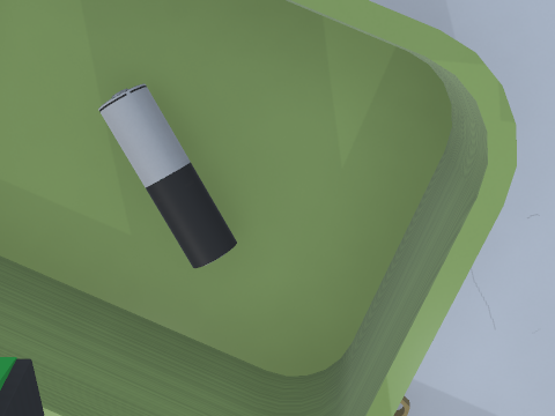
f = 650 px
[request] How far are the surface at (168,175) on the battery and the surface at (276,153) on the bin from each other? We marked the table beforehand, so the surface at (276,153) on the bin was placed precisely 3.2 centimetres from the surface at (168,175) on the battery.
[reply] The stated value is 3.2 centimetres.
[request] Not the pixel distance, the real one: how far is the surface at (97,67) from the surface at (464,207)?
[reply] Straight line: 11.4 centimetres.
